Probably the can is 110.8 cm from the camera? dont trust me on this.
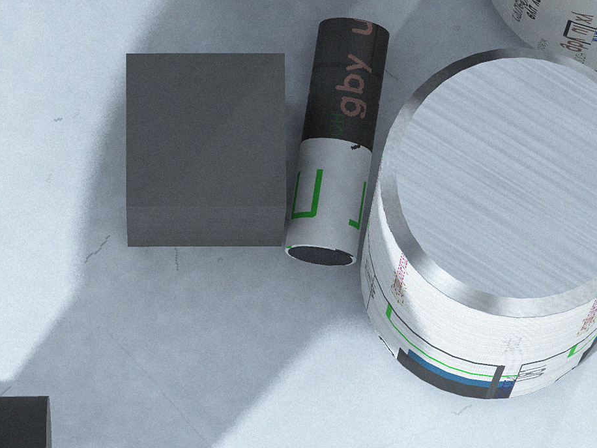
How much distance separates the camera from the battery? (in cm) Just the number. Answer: 106.3
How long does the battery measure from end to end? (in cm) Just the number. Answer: 7.2
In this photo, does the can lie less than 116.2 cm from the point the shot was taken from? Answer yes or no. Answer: Yes.
